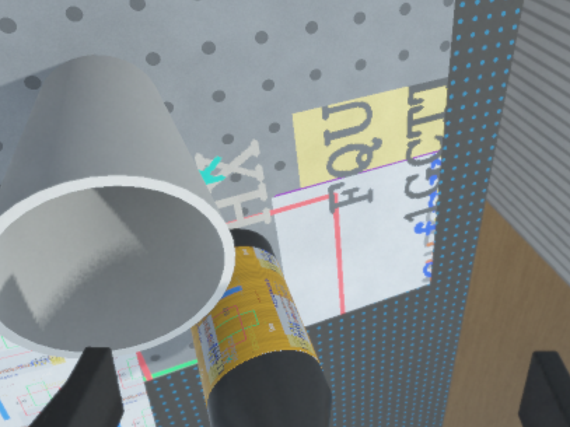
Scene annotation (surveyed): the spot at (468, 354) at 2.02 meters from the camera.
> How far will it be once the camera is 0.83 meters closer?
That would be 1.19 meters.
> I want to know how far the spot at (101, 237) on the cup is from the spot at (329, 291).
The 3D distance between the spot at (101, 237) on the cup and the spot at (329, 291) comes to 0.16 meters.
